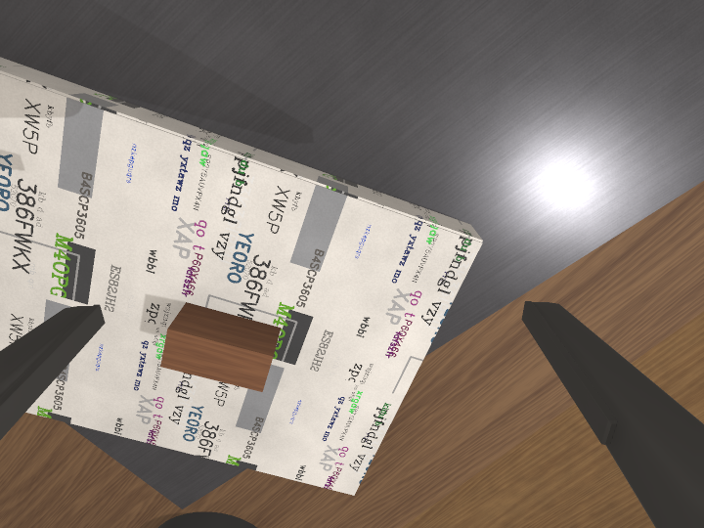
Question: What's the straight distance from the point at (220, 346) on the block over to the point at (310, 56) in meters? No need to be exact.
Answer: Roughly 0.13 m.

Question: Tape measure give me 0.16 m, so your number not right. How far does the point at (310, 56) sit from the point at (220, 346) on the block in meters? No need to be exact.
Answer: 0.16 m.

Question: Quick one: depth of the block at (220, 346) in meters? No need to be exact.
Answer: Roughly 0.24 m.

